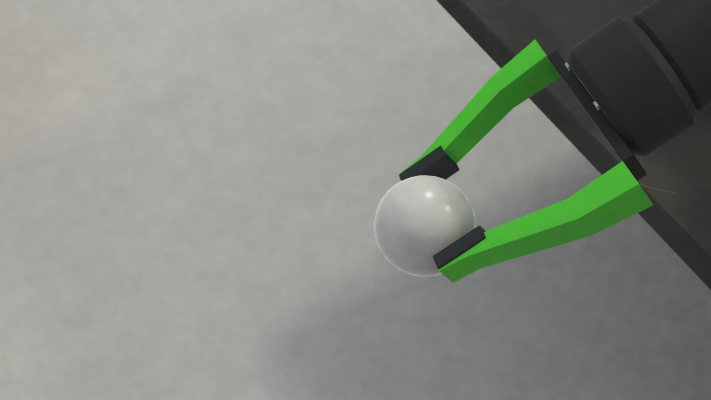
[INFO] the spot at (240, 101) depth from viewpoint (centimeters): 152.5
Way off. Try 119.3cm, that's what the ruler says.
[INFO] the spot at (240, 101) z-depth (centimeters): 119.3
